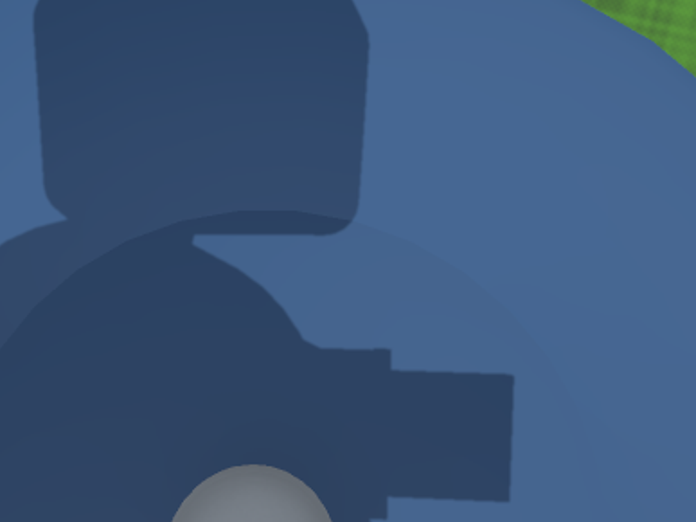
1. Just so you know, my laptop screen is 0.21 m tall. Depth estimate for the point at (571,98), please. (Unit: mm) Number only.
126
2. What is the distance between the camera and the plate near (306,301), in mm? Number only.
139
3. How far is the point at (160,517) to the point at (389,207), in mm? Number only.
81
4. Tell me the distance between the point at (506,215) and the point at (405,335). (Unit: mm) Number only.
32
